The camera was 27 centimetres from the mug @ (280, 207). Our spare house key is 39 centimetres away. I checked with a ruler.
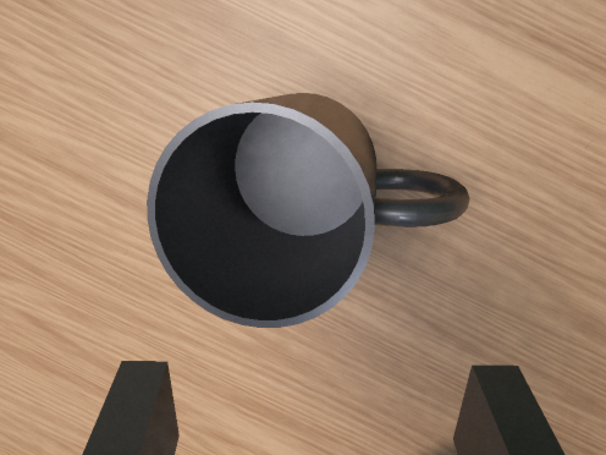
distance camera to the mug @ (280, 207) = 27 centimetres
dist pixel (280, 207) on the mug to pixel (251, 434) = 15.5 centimetres
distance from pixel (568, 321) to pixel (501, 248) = 5.4 centimetres
